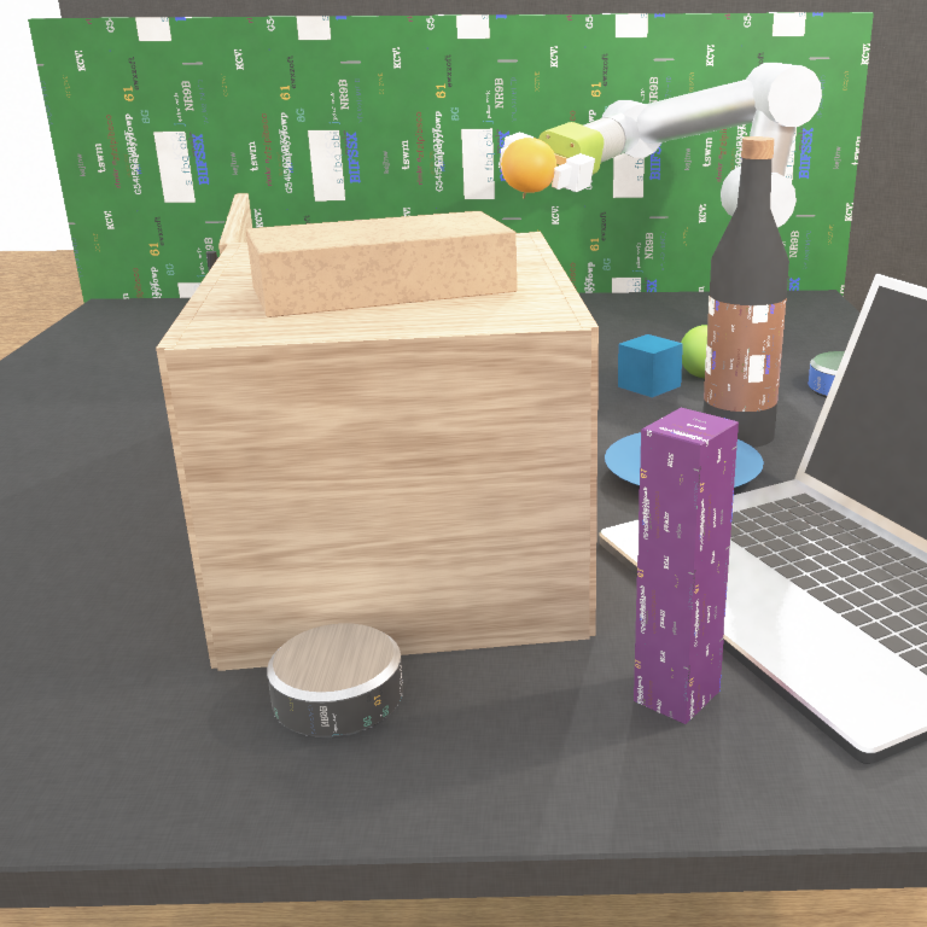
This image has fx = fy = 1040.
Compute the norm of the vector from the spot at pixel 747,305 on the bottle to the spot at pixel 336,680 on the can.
Around 0.56 m, point to point.

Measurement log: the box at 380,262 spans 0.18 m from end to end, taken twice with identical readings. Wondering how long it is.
0.18 m.

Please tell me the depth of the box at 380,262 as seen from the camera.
The camera is 0.704 m from the box at 380,262.

